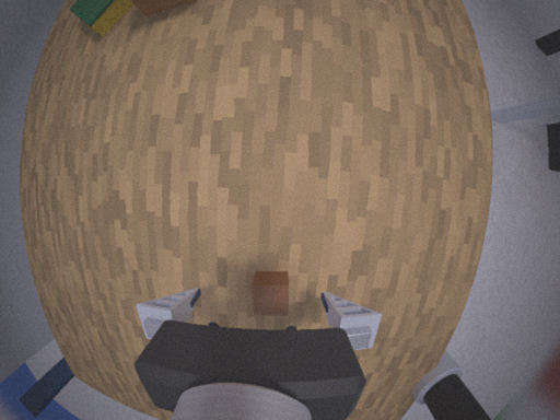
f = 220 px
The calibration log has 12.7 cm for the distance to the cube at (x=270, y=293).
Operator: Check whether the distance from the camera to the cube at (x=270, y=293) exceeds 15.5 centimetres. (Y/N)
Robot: N
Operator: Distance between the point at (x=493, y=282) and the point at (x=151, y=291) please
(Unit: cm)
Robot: 129.9 centimetres
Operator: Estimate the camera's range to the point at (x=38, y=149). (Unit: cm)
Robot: 13.8 centimetres
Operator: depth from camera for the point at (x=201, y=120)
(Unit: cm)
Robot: 13.5 centimetres
